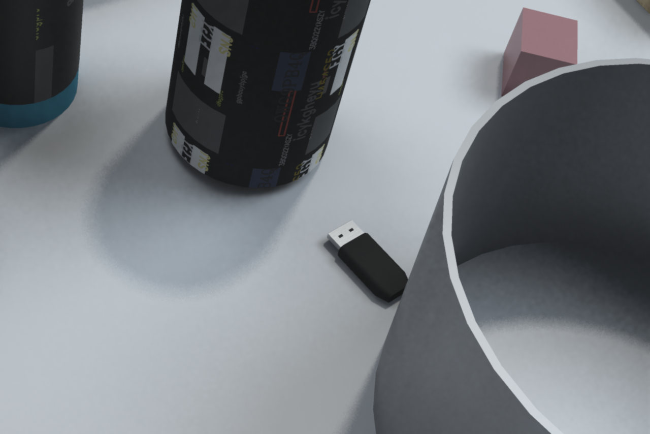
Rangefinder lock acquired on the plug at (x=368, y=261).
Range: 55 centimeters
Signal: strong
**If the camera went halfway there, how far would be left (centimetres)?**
27.5 cm

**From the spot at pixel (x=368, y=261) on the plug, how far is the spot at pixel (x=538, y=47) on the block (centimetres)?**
15 cm

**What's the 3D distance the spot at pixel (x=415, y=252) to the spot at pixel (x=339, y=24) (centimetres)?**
11.9 cm

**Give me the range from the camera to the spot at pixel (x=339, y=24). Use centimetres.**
49.9 cm

